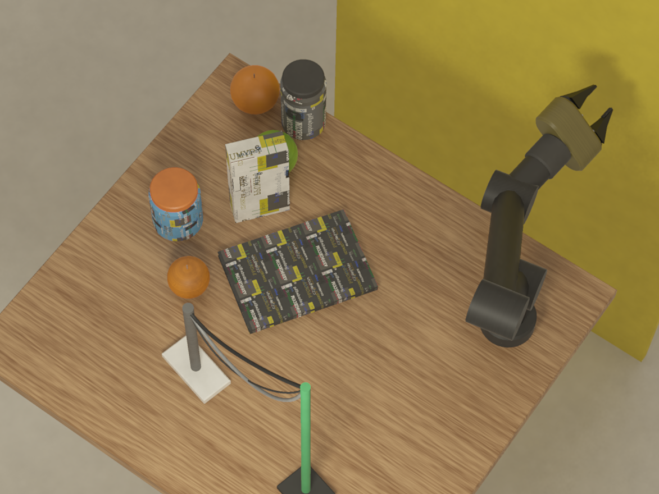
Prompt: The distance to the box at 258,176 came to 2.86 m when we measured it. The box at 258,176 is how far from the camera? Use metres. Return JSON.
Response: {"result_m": 2.86}

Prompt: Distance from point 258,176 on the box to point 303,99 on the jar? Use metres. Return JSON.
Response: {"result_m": 0.16}

